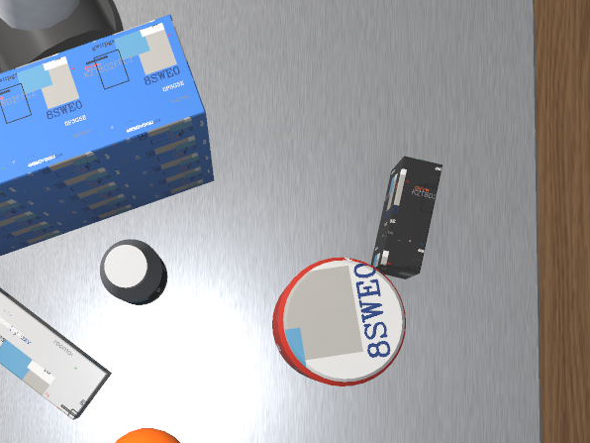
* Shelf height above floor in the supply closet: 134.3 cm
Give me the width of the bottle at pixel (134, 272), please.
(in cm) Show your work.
Distance ≈ 80.1 cm
Edge pixels: (112, 294), (154, 251)
Size in pixels = √((154 - 112)² + (294 - 251)²) = 60 px
Focal length ≈ 1120 px
Physical size = distance · size in pixels / focal length = 80.1 · 60 / 1120 = 4.3 cm
